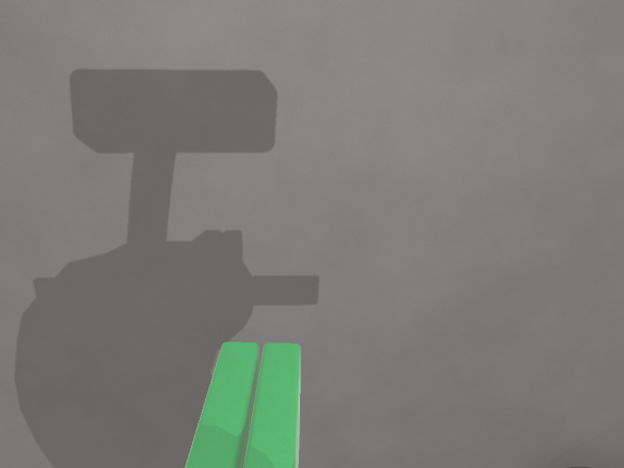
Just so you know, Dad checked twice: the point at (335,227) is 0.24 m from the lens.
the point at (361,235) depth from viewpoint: 0.243 m
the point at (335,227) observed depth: 0.24 m
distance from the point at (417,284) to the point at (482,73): 0.105 m
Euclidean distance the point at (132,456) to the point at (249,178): 0.182 m
